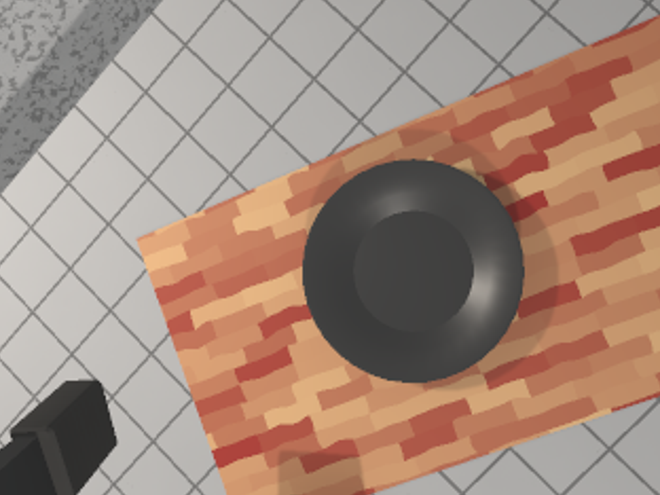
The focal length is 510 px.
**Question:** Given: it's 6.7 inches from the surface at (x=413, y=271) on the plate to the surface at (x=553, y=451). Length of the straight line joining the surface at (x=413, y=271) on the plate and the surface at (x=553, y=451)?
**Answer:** Straight line: 6.7 inches.

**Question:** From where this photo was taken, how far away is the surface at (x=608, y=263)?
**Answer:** Depth: 13.5 inches.

